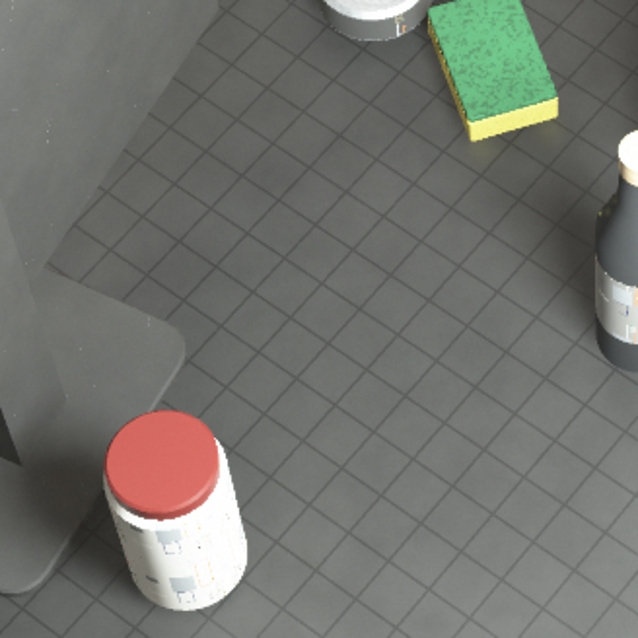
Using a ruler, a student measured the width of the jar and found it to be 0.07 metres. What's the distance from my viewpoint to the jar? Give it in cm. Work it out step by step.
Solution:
True size = 7.0 cm (as stated)
Edges: (116, 528), (231, 492)
Apparent size = √((231 − 116)² + (528 − 492)²) = 121 px
Focal length ≈ 3020 px
Distance = focal length × true size / apparent size = 3020 × 7.0 / 121 = 174.7 cm
